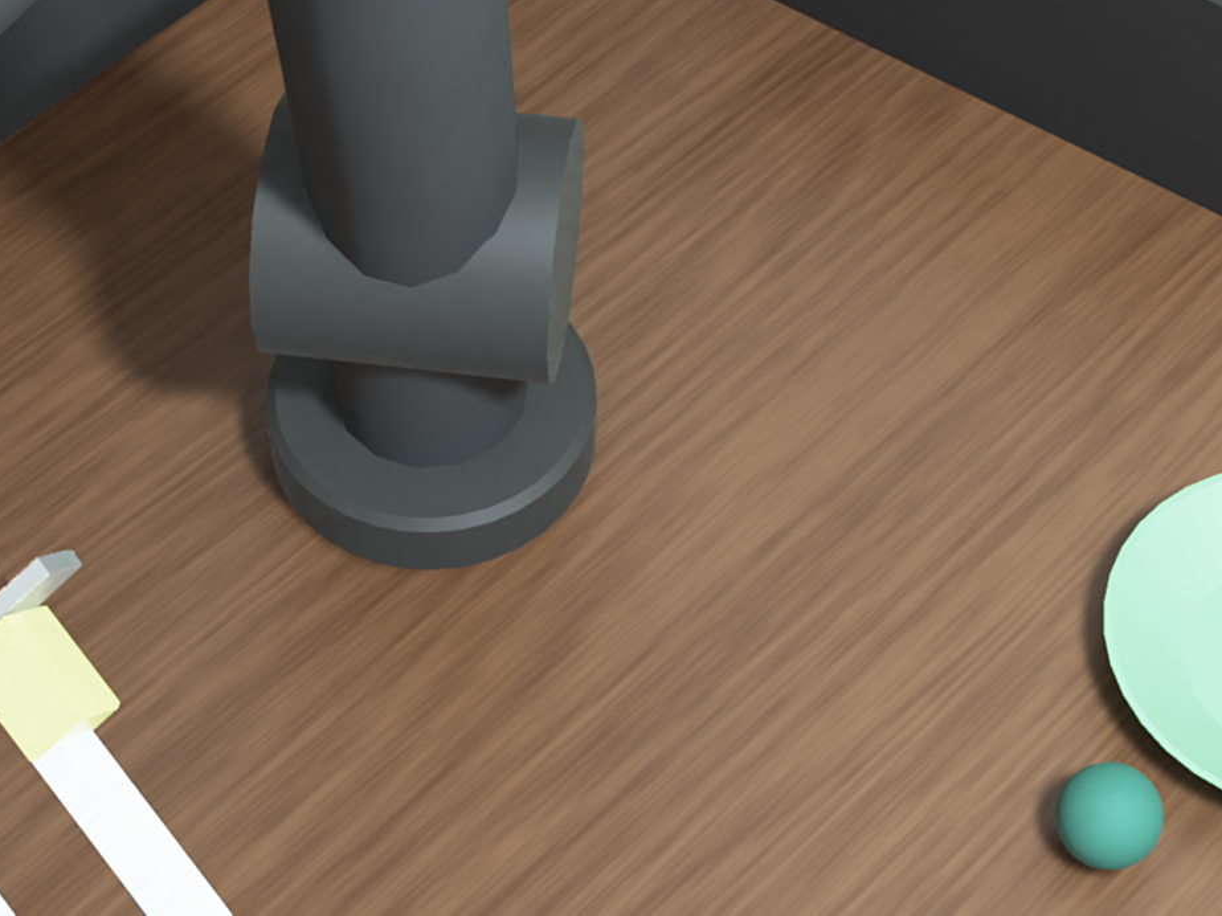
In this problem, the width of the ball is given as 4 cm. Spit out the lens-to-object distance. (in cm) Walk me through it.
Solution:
Physical size ~ 4.0 cm (your figure)
Endpoints: (1055, 816), (1163, 816)
Size in the image = 1163 - 1055 = 108 px
Focal length ~ 3080 px
Distance from the camera = focal length * physical size / size in the image = 3080 * 4.0 / 108 = 114.1 cm
